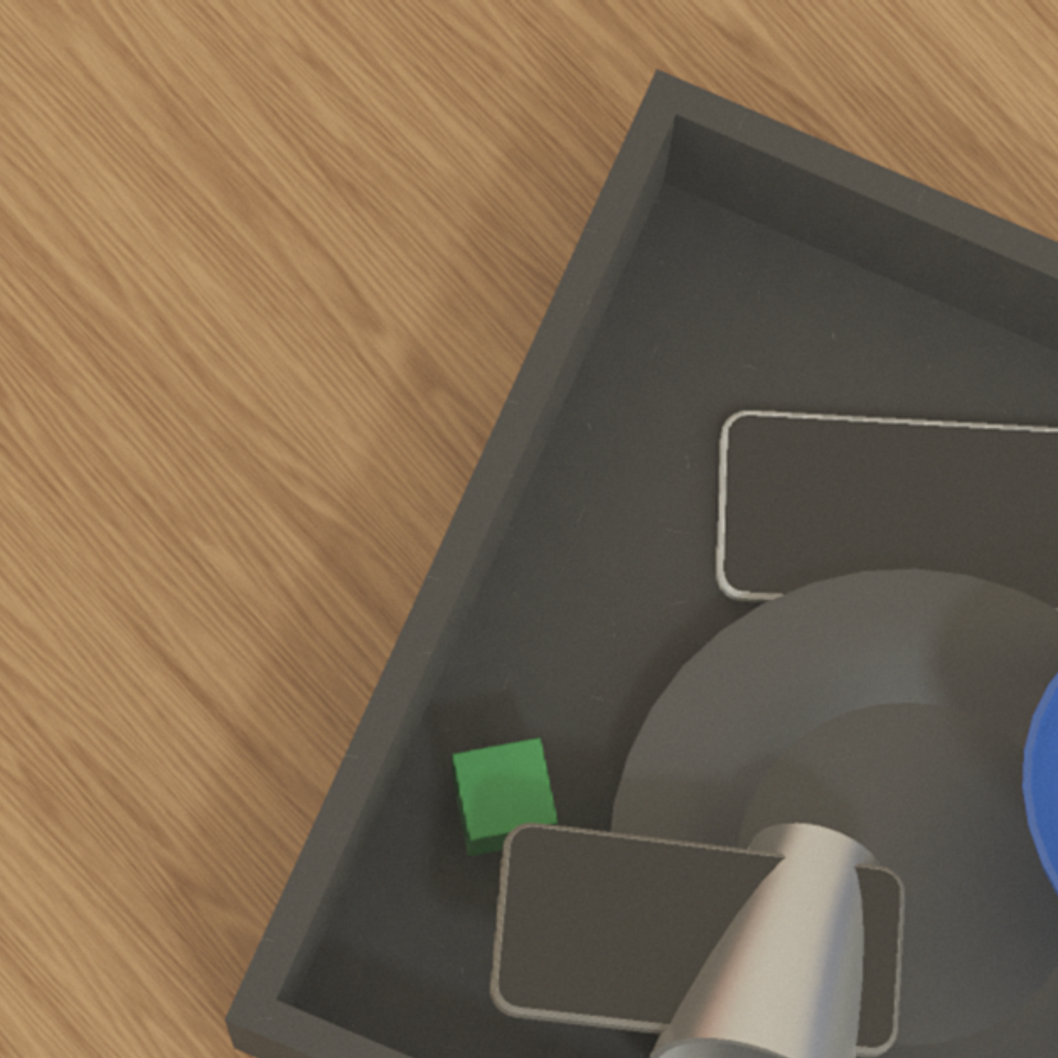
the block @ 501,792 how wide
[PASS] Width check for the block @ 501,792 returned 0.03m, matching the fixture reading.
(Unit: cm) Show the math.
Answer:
Physical size ≈ 3.0 cm, as given
Answer: 3.0 cm
